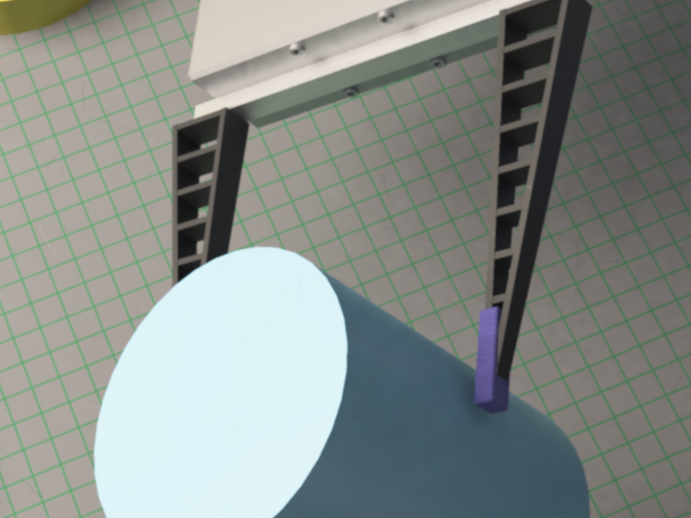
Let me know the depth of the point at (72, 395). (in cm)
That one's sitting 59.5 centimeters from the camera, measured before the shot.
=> The camera is 59.5 centimetres from the point at (72, 395).
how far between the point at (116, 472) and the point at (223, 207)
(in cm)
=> 12.8 centimetres
